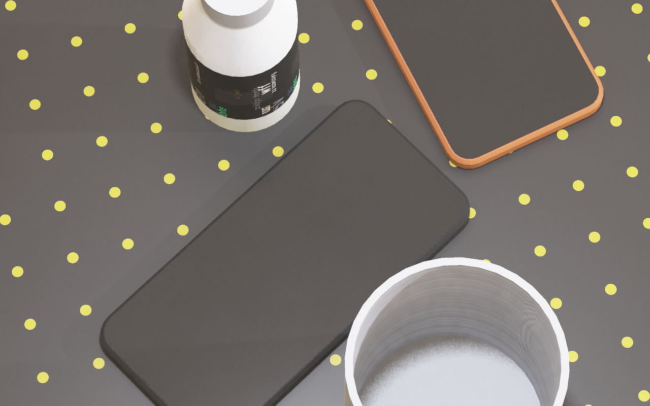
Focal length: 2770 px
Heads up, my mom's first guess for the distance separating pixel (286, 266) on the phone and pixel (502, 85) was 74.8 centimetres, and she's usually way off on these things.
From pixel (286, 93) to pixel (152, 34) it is 7.3 centimetres.
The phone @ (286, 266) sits 115.4 centimetres from the camera.
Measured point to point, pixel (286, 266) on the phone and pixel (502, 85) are 12.2 centimetres apart.
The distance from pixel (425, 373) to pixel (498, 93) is 12.7 centimetres.
